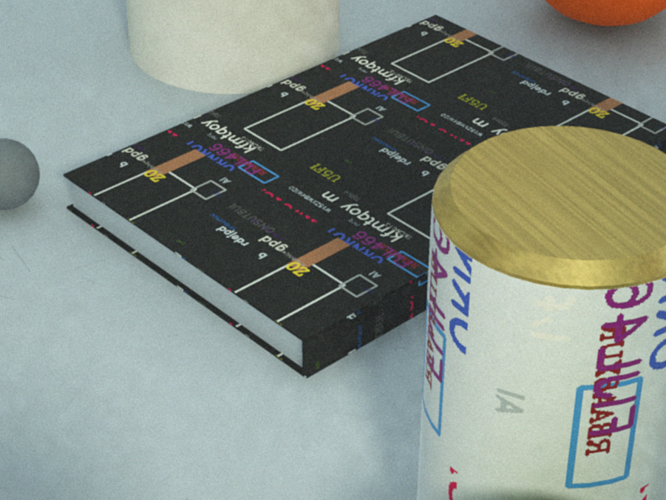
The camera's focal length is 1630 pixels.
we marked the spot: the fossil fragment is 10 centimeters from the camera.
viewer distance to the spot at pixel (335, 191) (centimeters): 57.7
